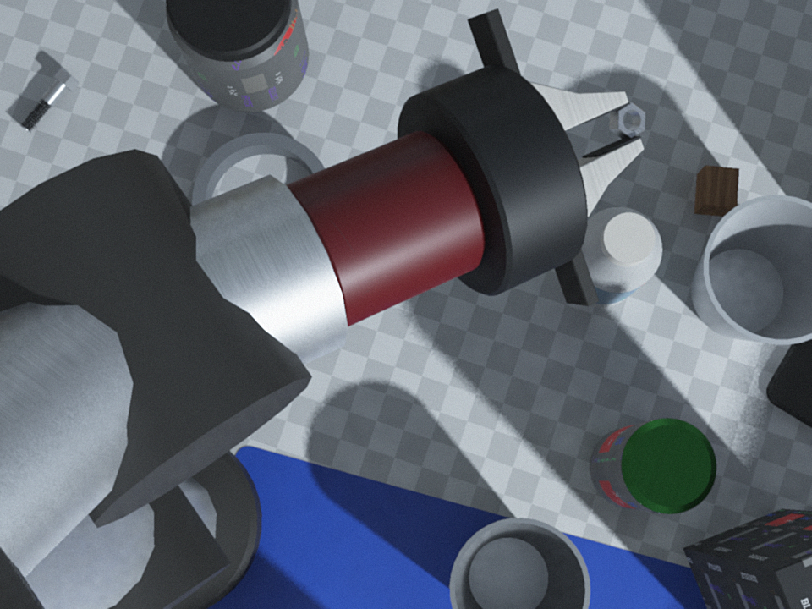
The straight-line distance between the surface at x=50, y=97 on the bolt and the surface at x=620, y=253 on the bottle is 39.8 cm.
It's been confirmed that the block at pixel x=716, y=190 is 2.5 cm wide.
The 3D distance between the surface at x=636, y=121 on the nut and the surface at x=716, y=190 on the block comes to 30.9 cm.
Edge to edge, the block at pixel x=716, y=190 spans 2.5 cm.
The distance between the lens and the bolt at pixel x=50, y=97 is 80.9 cm.
